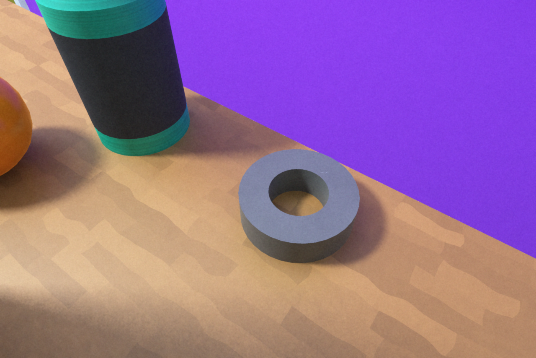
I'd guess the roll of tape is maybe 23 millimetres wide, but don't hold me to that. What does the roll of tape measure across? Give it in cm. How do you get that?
Distance ≈ 18.9 cm
Endpoints: (239, 206), (358, 206)
Span in pixels = 358 - 239 = 119 px
Focal length ≈ 370 px
Physical span = distance × span in pixels / focal length = 18.9 × 119 / 370 = 6.1 cm
